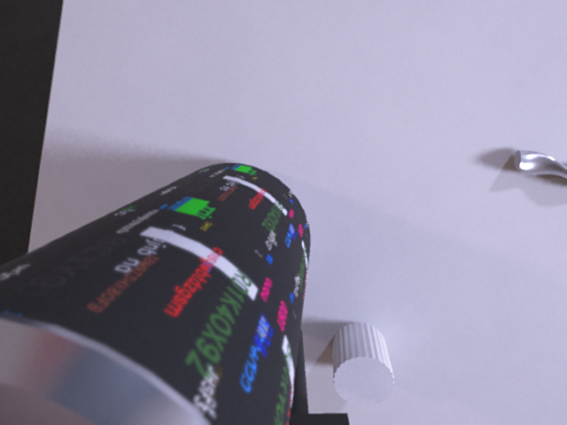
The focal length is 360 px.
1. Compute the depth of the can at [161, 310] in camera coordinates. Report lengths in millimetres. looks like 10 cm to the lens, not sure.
49
